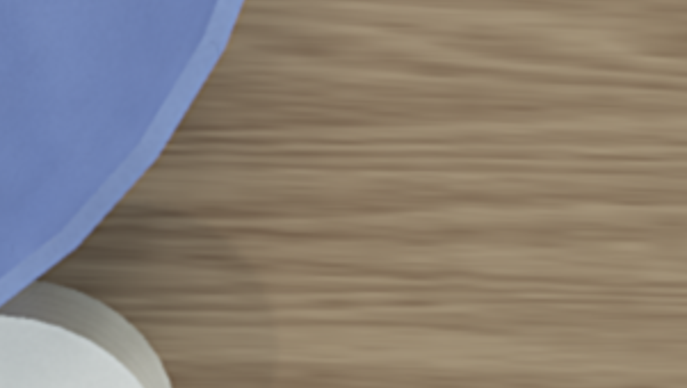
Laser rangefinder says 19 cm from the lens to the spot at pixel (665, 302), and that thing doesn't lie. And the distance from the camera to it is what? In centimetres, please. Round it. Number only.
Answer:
19
